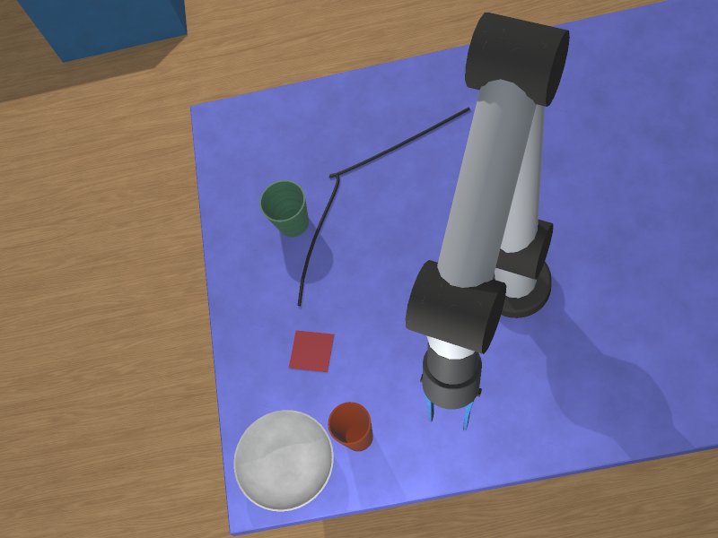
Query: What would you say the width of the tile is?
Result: Width-wise, the tile comes in at 0.07 meters.
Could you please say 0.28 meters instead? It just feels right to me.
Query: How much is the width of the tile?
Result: The physical width of the tile comes out to 0.07 meters.
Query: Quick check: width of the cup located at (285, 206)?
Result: The true width of the cup located at (285, 206) is 0.1 meters.
